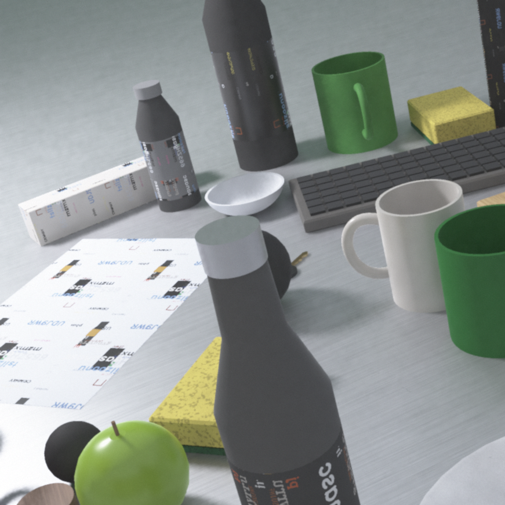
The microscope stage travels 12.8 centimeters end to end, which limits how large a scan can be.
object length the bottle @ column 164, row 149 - 15.1 centimeters
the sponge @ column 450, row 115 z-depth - 111.4 centimeters
